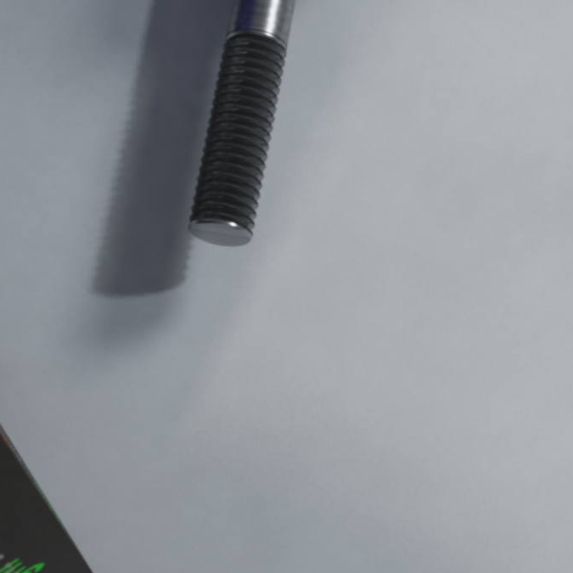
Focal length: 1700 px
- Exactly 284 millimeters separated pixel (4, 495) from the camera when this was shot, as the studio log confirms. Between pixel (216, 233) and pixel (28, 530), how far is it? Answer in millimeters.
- 110 millimeters.
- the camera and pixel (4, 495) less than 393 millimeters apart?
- Yes.
